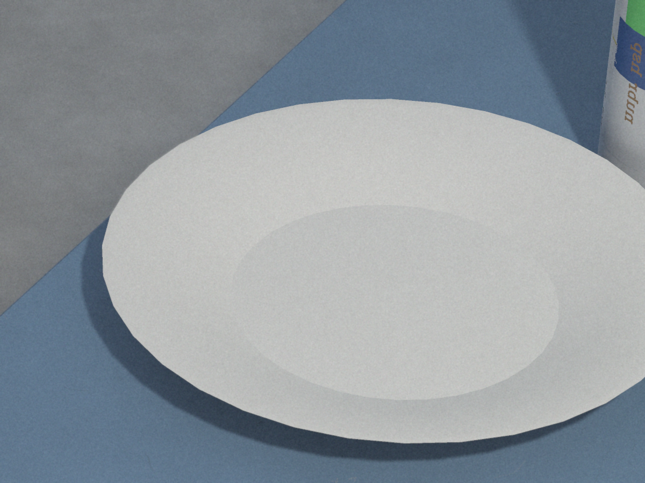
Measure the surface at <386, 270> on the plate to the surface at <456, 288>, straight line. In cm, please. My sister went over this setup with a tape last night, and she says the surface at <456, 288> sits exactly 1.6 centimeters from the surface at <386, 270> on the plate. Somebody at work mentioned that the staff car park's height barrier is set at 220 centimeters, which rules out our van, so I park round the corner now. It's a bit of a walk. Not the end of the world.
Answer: 1.6
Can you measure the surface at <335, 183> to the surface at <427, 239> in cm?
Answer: 2.7
